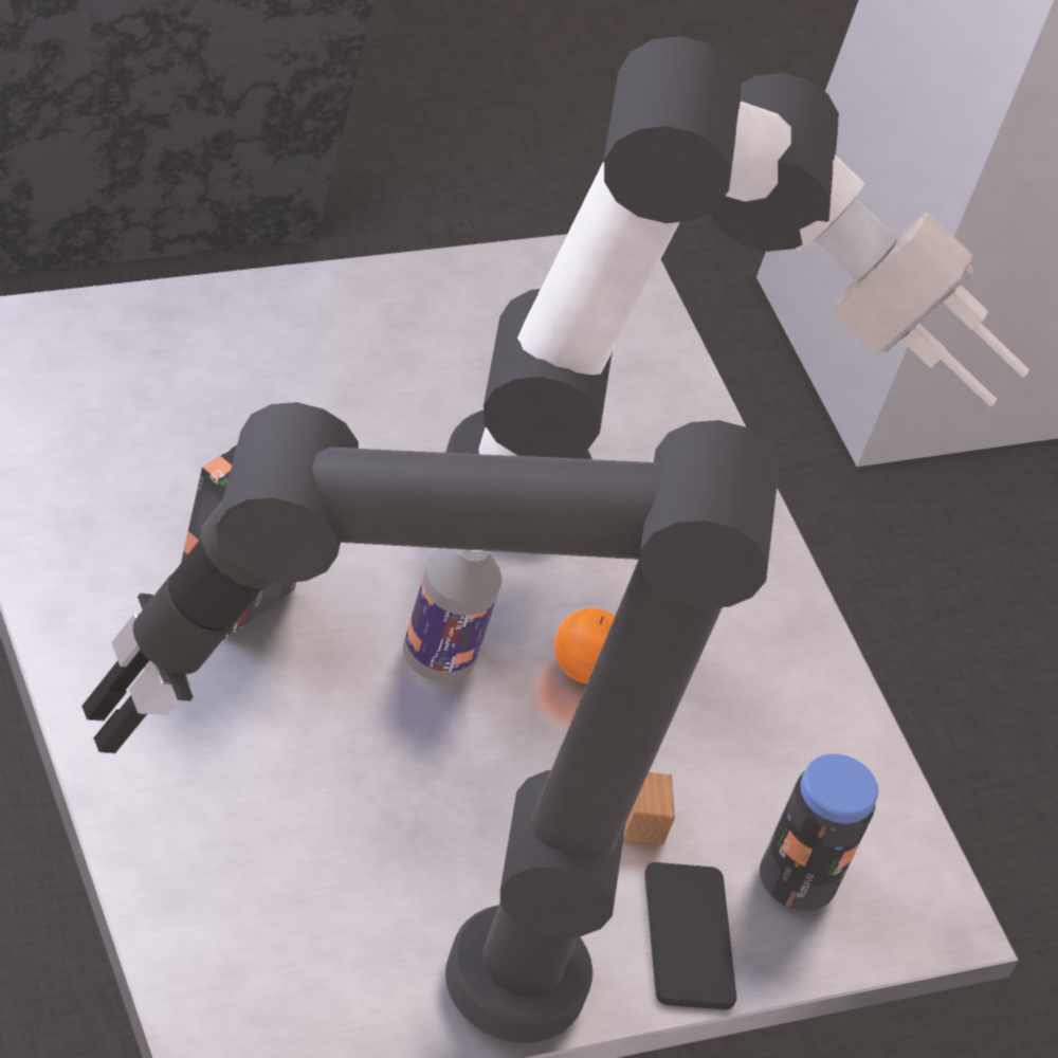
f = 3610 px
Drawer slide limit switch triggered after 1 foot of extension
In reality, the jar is 0.2 feet wide.
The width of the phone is 0.2 feet.
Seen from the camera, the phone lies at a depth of 10.1 feet.
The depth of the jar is 10 feet.
